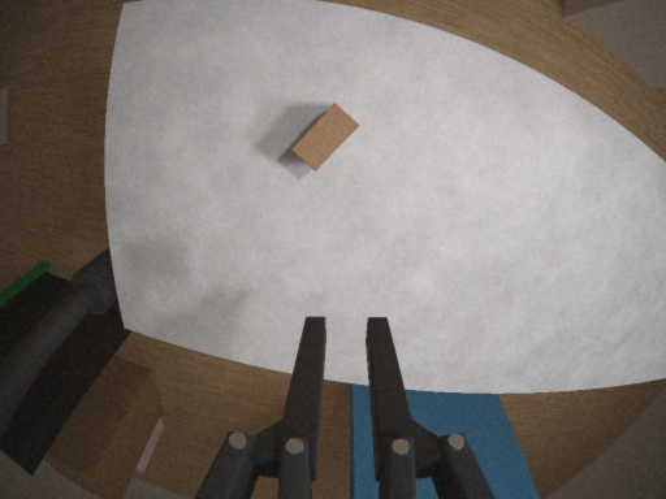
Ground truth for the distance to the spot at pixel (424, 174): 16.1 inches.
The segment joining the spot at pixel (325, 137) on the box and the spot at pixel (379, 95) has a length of 4.2 inches.
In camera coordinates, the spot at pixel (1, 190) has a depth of 54.4 inches.
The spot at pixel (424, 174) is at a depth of 16.1 inches.
